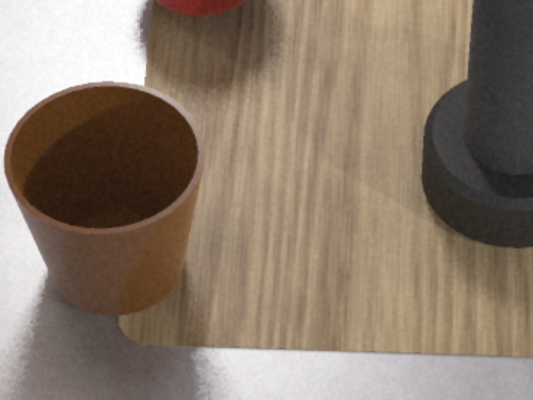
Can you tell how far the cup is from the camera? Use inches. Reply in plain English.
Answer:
That's 43 inches.
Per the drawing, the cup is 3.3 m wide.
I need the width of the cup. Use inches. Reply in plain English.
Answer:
About 3.3 inches, going by the photo. Is 3.3 m a typo?
